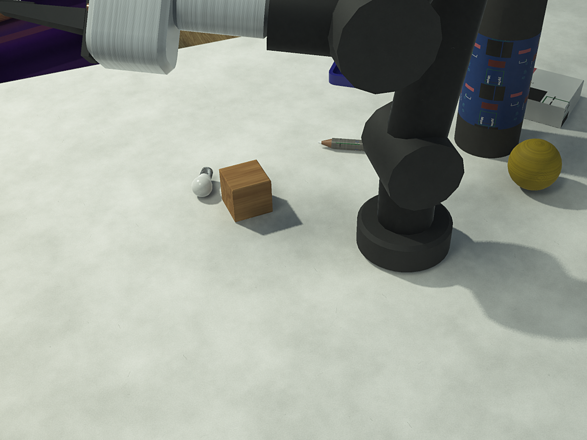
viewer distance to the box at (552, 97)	37 inches
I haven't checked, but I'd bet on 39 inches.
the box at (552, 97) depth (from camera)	37 inches
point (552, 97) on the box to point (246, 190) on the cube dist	16 inches
